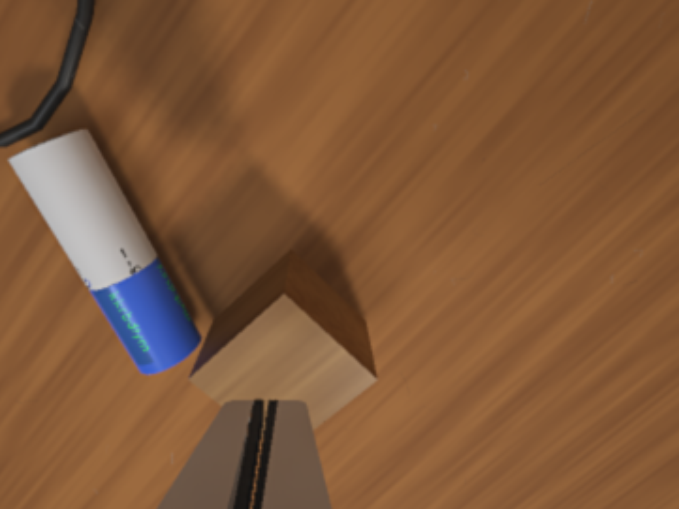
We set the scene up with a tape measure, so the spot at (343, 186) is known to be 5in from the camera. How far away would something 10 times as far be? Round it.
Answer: Going by the figure you gave, it's 50in.
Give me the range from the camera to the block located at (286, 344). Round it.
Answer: That's 4in.
